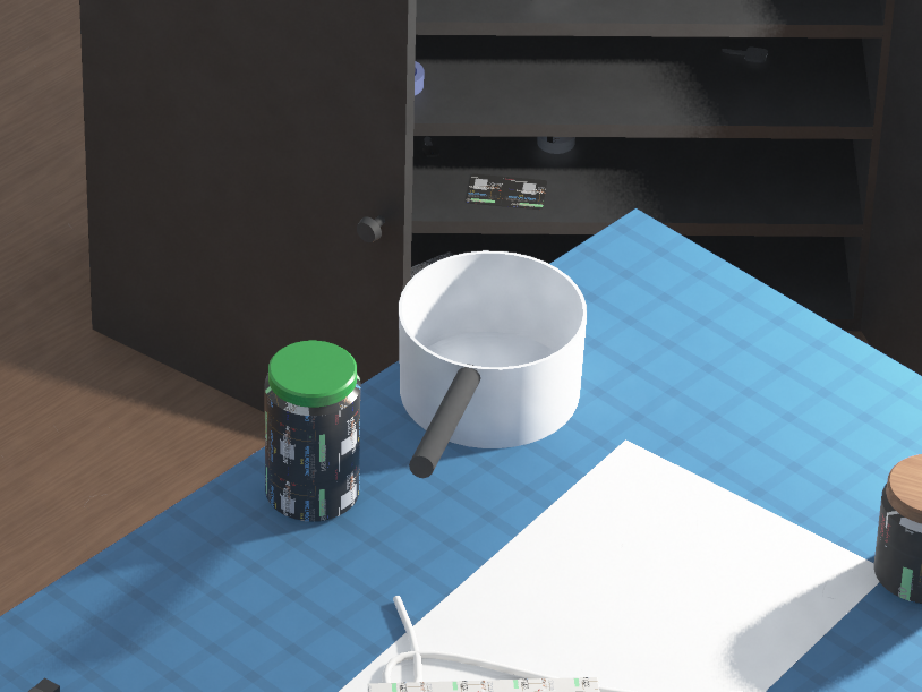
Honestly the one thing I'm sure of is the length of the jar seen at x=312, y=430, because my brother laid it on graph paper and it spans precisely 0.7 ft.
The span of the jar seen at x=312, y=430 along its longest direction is 0.7 ft.
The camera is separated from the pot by 18.4 ft.
